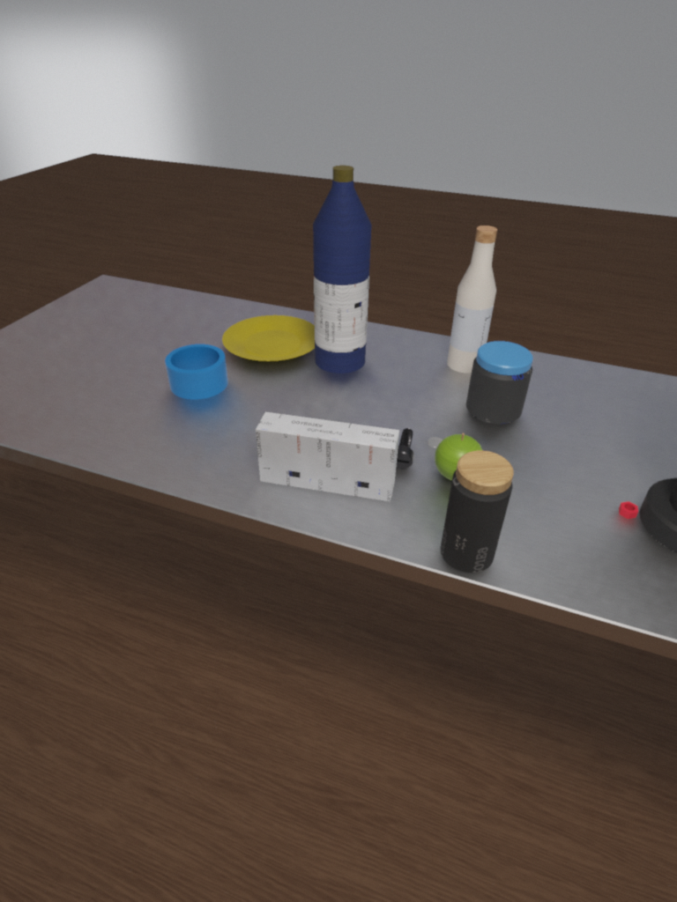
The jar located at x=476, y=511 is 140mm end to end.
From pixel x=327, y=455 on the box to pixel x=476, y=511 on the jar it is 210mm.
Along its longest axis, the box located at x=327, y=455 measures 176mm.
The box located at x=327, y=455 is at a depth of 728mm.
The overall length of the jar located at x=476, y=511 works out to 140mm.
